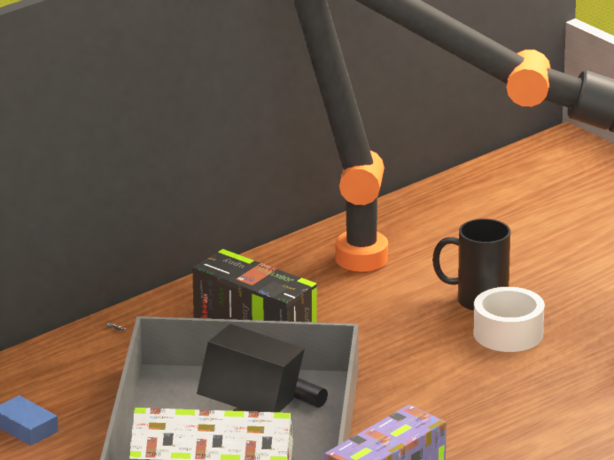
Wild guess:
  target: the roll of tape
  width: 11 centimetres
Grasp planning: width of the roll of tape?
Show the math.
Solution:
Depth ≈ 433.0 cm
Edges: (474, 319), (543, 319)
Size in pixels = 543 - 474 = 69 px
Focal length ≈ 3150 px
Physical size = depth · size in pixels / focal length = 433.0 · 69 / 3150 = 9.5 cm
